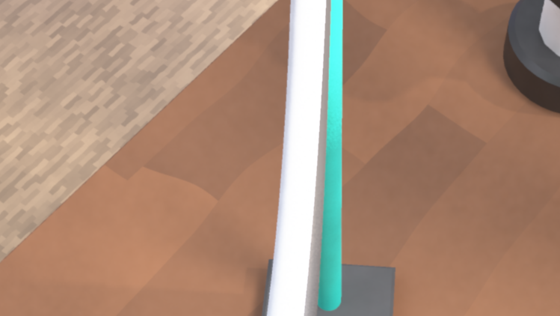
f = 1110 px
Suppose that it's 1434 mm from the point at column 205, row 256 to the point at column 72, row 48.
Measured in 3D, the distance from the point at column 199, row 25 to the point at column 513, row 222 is 1457 mm.
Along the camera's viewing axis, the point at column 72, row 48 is 2297 mm out.
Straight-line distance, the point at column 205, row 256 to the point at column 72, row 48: 1434 mm.
